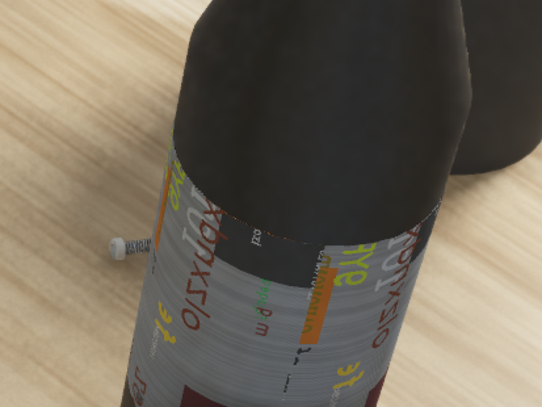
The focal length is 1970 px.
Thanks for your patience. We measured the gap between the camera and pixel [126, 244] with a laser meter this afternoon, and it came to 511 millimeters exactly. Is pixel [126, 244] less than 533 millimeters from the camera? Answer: Yes
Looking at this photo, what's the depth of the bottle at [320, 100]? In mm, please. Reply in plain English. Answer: Depth: 353 millimeters.
